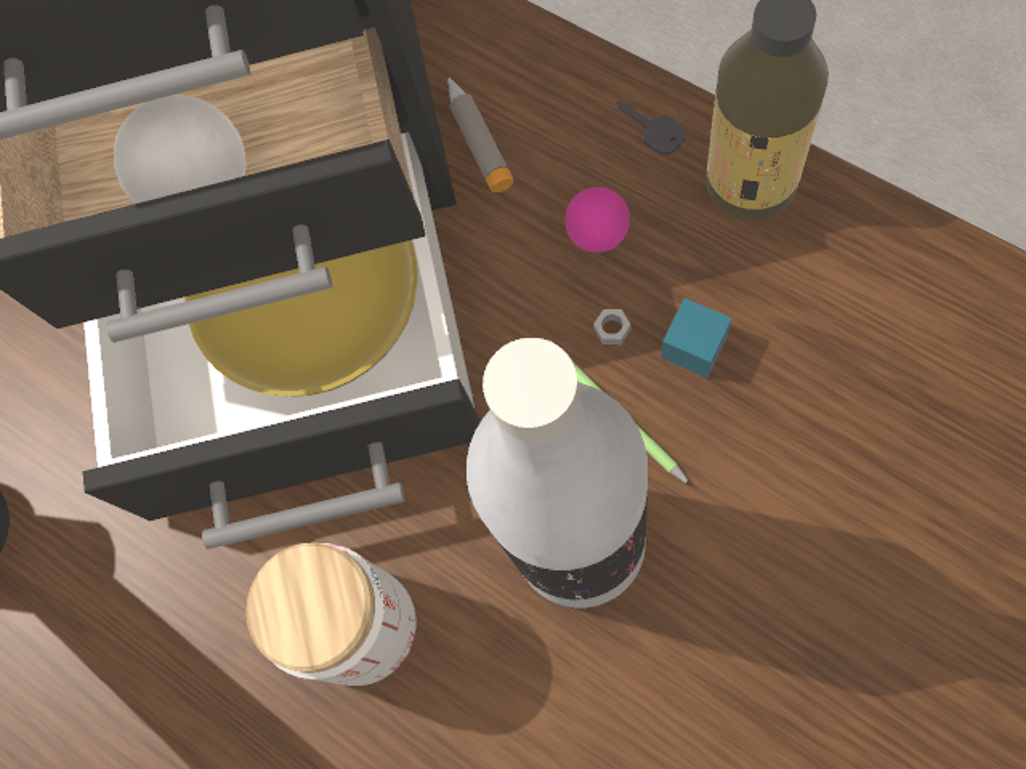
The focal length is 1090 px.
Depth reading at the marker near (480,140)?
I'd say 698 mm.
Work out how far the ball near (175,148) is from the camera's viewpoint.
The ball near (175,148) sits about 539 mm away.
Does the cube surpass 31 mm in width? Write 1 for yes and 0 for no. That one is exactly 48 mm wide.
1
